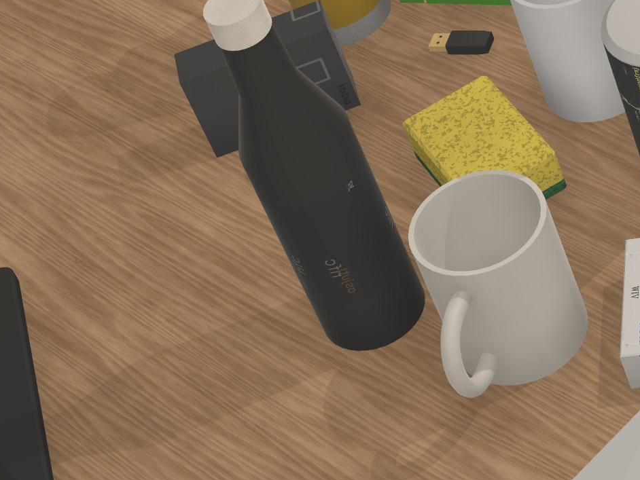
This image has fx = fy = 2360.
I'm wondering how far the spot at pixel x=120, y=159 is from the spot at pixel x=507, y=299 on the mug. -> 36.3 cm
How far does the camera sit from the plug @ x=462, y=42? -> 143.1 cm
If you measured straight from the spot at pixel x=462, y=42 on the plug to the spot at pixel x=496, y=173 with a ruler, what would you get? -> 22.3 cm
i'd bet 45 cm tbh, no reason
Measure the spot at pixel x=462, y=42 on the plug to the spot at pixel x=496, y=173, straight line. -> 22.3 cm
